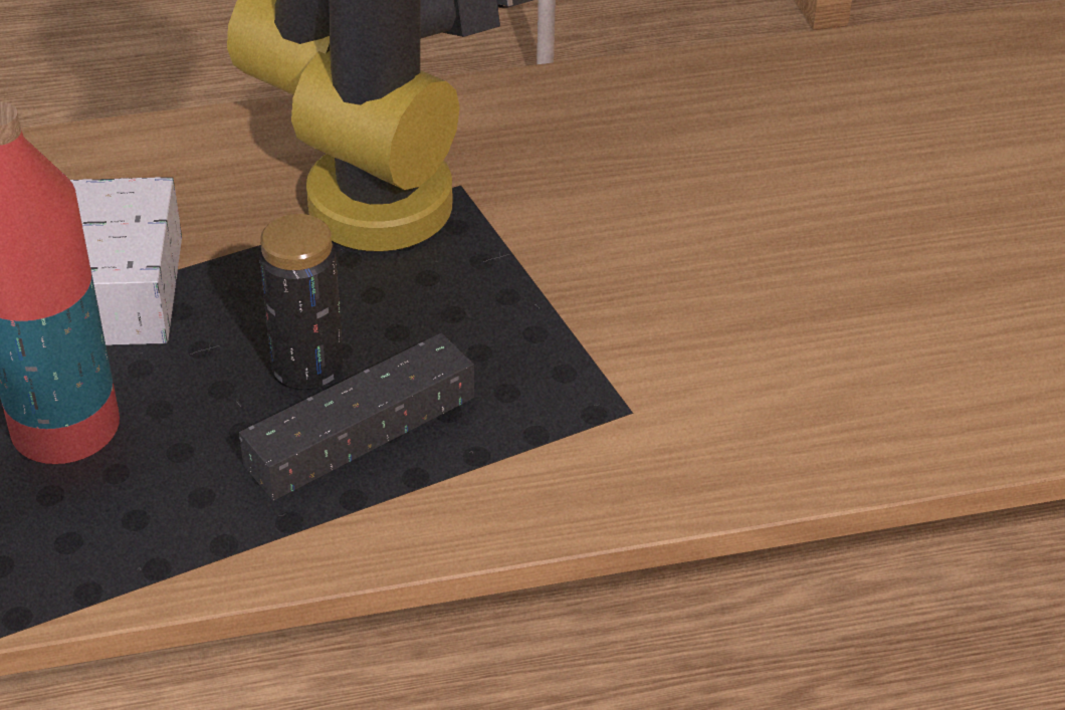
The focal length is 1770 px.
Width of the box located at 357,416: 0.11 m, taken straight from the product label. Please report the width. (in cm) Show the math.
True size ≈ 11.0 cm, as given
So the width is 11.0 cm.
